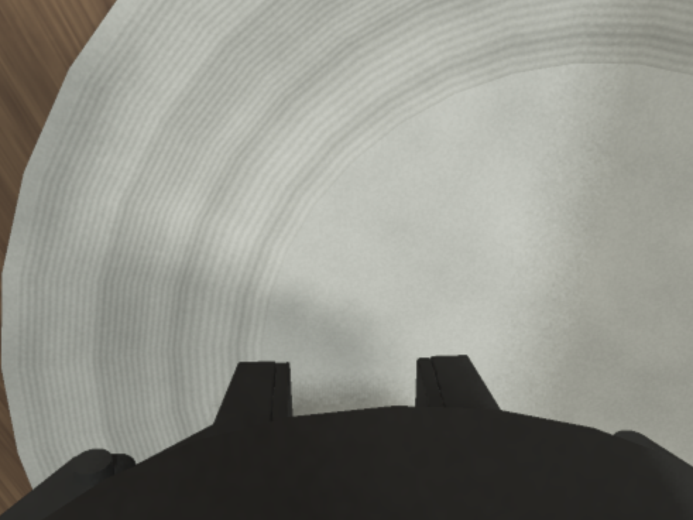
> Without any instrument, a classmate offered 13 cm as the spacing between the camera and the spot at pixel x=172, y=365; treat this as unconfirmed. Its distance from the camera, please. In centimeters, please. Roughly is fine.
17
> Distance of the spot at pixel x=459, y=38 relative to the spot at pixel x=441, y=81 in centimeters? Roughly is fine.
1
